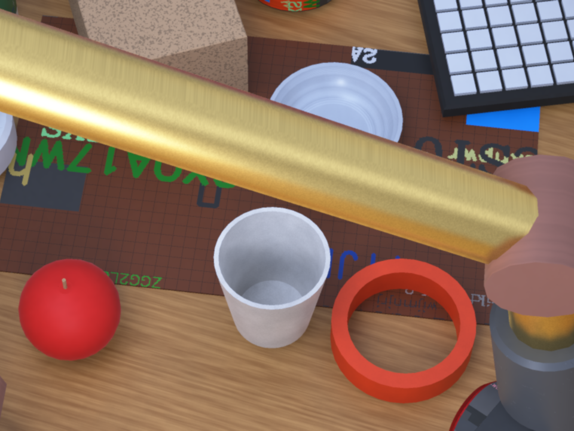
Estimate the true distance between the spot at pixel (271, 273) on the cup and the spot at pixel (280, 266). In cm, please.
1.1
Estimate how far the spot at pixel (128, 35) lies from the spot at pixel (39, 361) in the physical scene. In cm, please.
23.6
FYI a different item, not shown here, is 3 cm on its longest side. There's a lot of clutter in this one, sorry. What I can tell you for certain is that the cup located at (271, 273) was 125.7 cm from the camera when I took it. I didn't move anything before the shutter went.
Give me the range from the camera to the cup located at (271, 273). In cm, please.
125.7
